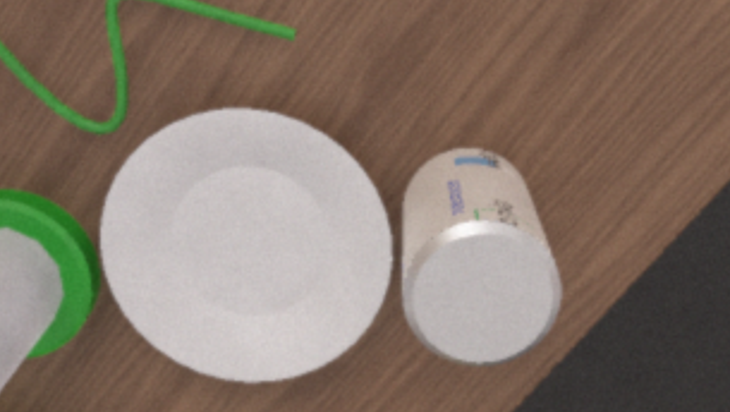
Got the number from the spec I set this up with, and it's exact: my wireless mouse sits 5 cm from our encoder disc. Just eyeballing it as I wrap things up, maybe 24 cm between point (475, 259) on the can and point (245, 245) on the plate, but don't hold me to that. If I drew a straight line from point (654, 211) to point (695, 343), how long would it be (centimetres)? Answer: 114
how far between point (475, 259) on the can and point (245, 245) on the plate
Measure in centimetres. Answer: 17
